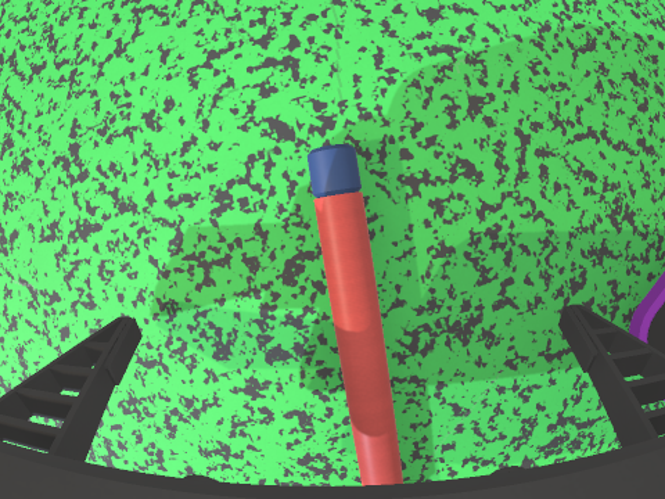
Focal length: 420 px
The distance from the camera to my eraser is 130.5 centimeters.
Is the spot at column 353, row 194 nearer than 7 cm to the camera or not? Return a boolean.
False
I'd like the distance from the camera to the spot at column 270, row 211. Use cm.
9.9
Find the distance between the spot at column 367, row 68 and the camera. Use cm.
9.5
